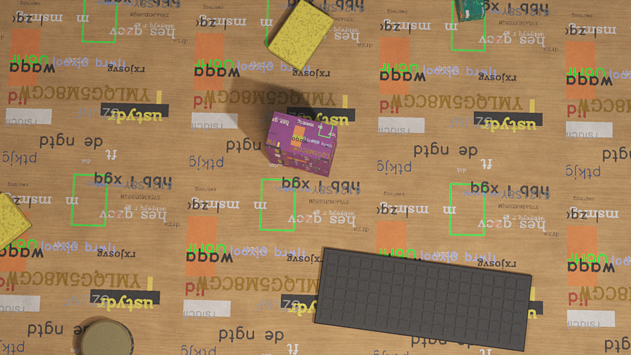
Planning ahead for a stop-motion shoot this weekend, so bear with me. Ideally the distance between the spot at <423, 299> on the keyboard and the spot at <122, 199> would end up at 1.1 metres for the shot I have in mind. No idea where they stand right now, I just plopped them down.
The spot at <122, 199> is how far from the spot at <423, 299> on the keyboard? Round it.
approximately 0.5 metres
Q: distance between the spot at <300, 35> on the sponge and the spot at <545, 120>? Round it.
approximately 0.5 metres
